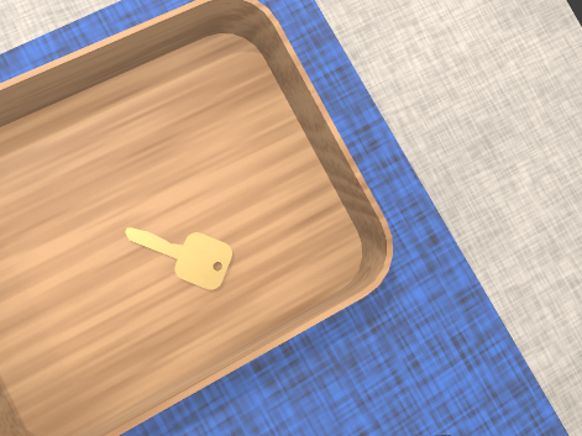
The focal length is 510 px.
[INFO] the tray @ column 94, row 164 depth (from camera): 22.3 cm
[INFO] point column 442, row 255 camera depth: 25.1 cm
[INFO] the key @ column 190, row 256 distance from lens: 22.2 cm
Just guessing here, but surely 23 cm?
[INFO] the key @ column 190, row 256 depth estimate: 22.2 cm
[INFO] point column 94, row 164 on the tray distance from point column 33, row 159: 2.6 cm
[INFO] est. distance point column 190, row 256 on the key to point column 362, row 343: 8.8 cm
